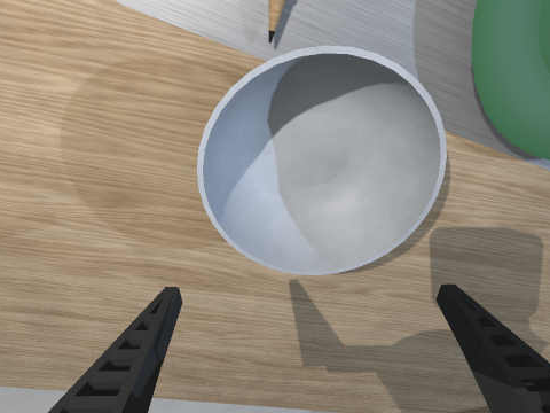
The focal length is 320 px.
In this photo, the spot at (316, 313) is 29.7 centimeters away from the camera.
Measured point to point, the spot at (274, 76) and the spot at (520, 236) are 23.7 centimeters apart.
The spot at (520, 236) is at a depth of 25.5 centimeters.
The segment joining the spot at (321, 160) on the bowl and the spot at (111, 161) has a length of 14.2 centimeters.
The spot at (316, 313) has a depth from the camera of 29.7 centimeters.
